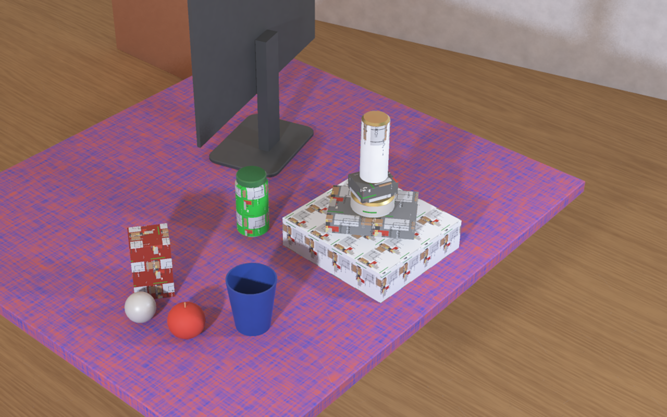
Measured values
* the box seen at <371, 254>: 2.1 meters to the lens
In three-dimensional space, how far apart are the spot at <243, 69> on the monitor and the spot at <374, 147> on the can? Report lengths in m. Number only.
0.41
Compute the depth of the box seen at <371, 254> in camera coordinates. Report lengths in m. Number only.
2.1
